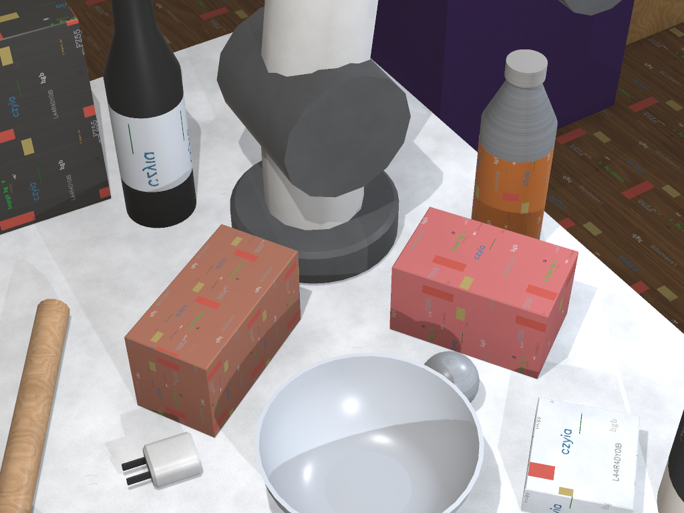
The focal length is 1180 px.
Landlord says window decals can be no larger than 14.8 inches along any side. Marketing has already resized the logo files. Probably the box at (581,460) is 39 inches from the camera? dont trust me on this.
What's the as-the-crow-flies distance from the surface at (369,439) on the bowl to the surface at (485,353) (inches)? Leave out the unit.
4.6
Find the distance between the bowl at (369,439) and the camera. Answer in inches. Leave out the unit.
32.4
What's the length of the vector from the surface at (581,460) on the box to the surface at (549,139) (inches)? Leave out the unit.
9.5
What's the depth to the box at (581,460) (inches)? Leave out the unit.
30.9
